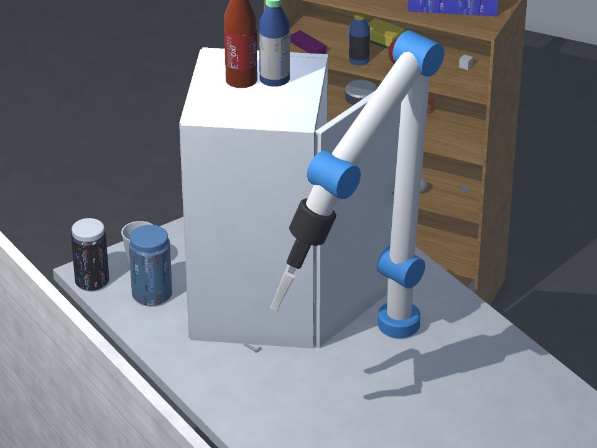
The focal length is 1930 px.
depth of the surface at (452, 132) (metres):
4.92
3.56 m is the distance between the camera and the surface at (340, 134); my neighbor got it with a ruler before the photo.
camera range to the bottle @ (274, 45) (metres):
3.58
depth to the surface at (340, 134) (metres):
3.56
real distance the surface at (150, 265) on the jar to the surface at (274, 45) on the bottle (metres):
0.55
